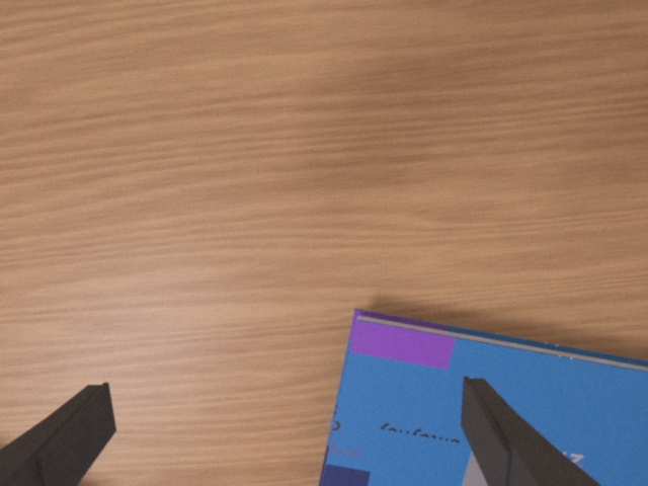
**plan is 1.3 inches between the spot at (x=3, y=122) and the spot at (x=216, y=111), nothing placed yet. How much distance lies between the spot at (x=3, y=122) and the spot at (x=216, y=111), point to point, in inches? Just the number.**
2.9

